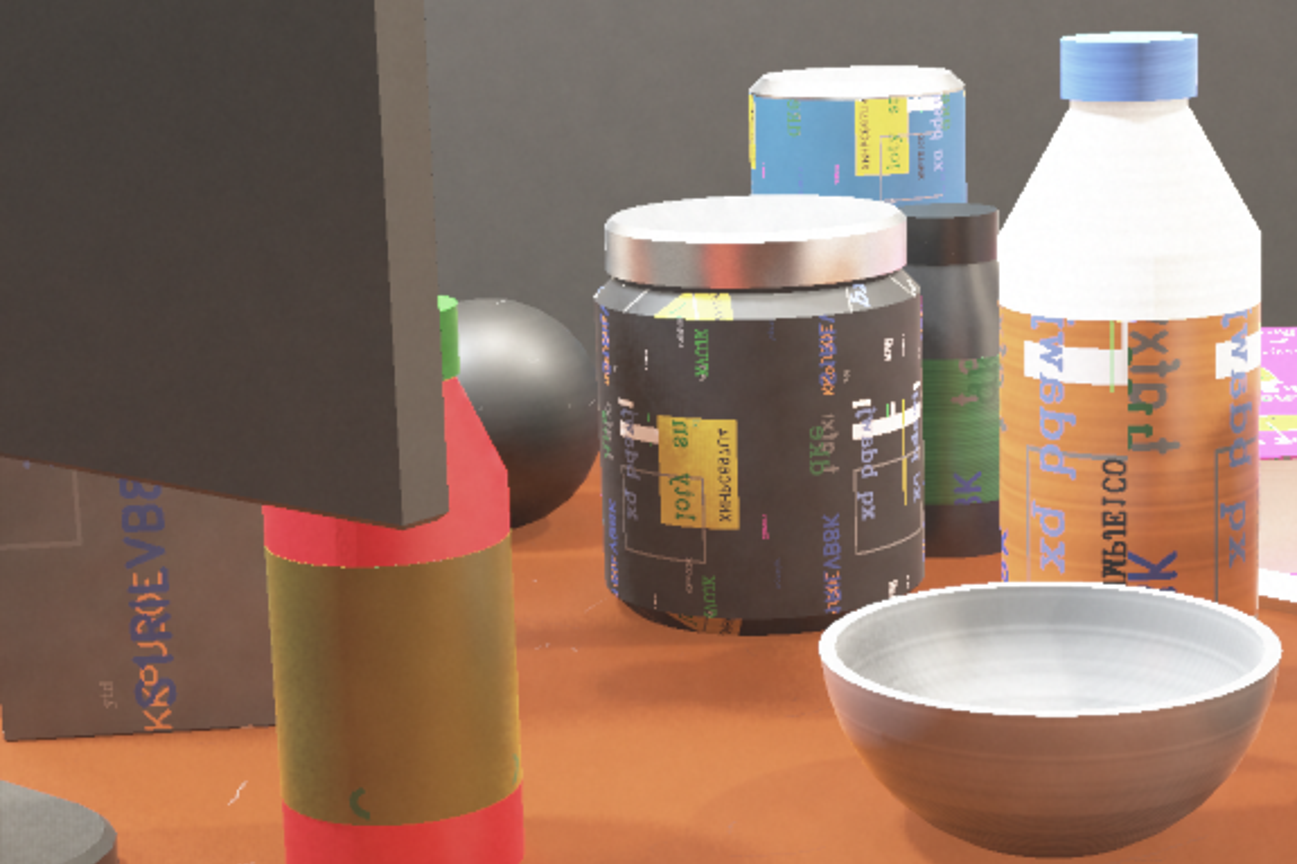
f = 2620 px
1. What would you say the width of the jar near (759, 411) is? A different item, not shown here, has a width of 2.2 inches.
3.2 inches
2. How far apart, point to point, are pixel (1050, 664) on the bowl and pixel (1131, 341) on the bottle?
2.9 inches
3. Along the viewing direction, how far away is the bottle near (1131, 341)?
22.3 inches
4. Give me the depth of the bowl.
21.5 inches
